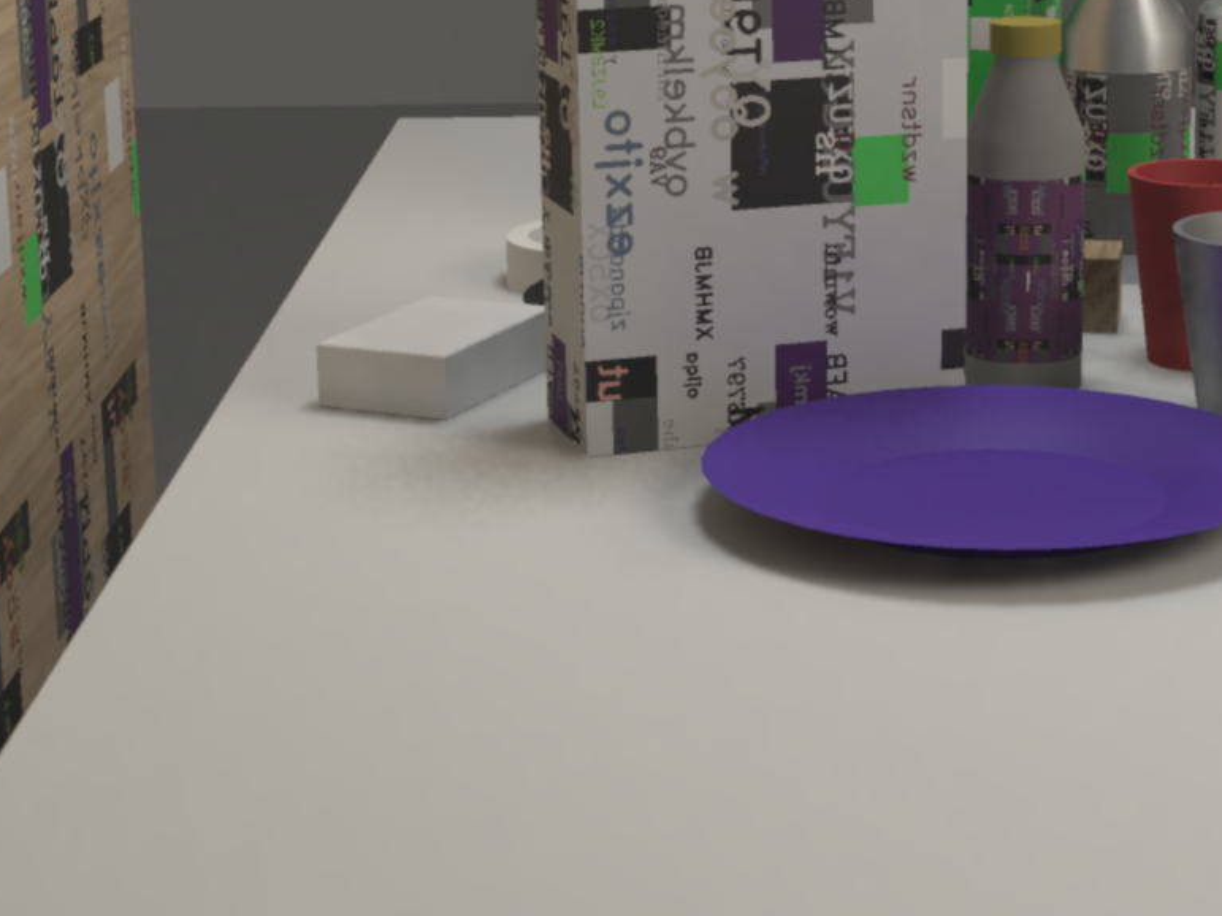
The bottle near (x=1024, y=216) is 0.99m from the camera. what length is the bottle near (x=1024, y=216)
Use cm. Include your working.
Depth = 99.0 cm (your figure)
Edge pixels: (1023, 383), (1027, 17)
Apparent size = √((1027 - 1023)² + (383 - 17)²) = 366 px
Focal length ≈ 3040 px
Physical size = depth · apparent size / focal length = 99.0 · 366 / 3040 = 11.9 cm
